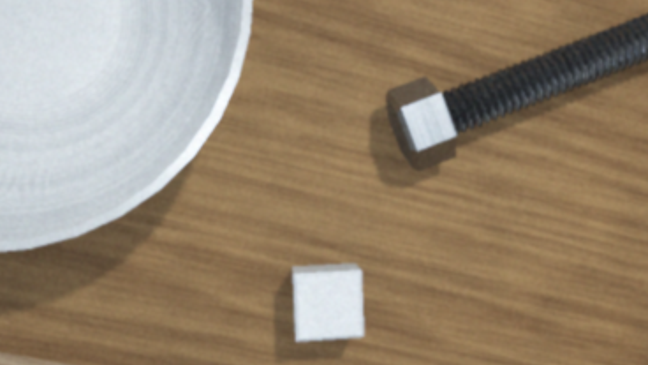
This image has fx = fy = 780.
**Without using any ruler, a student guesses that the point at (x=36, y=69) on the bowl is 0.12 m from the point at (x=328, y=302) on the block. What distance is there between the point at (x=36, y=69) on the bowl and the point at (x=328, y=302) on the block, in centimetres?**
14.8

